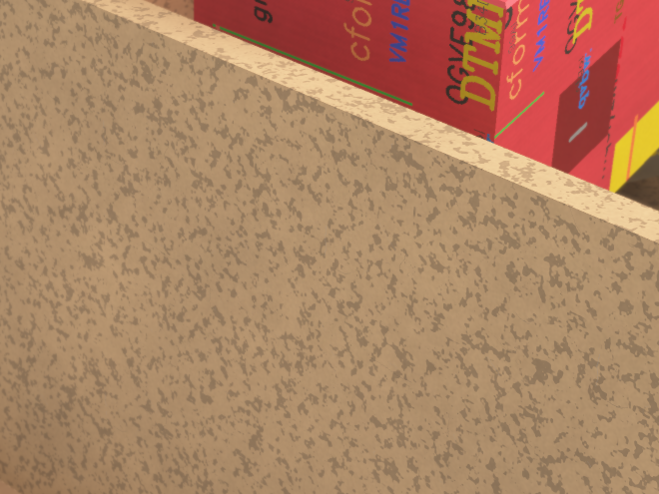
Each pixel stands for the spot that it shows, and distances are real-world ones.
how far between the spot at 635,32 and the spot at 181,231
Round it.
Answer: 10 centimetres
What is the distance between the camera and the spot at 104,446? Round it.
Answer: 42 centimetres
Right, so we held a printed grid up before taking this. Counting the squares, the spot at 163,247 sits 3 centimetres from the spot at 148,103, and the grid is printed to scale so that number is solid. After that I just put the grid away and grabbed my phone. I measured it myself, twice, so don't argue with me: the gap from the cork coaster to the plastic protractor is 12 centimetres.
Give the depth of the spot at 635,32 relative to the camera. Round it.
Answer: 44 centimetres
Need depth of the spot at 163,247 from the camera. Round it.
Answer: 41 centimetres
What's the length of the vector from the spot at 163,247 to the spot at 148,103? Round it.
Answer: 3 centimetres
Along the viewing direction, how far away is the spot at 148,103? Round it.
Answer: 40 centimetres
